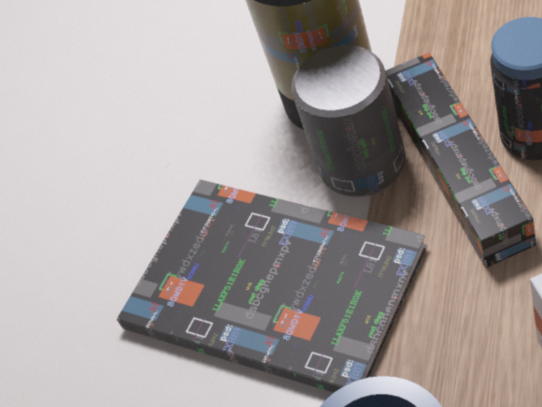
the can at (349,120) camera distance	87.3 centimeters
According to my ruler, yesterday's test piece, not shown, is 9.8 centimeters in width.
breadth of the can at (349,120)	7.1 centimeters
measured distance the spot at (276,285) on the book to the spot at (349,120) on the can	14.1 centimeters
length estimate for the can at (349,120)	12.4 centimeters
